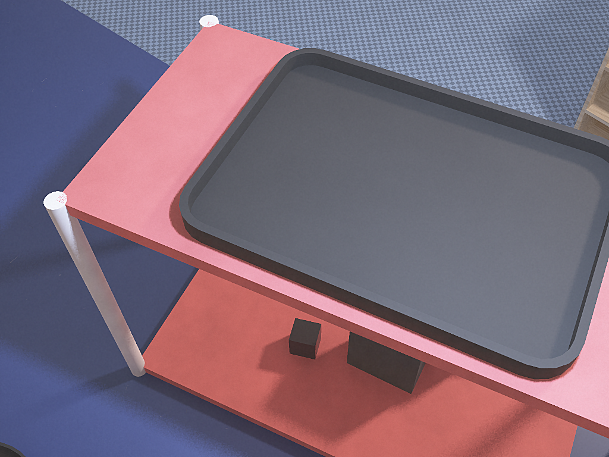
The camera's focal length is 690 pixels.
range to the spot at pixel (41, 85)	1036 millimeters
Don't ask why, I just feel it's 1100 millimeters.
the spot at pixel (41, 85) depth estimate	1036 millimeters
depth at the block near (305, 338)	737 millimeters
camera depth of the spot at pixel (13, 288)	833 millimeters
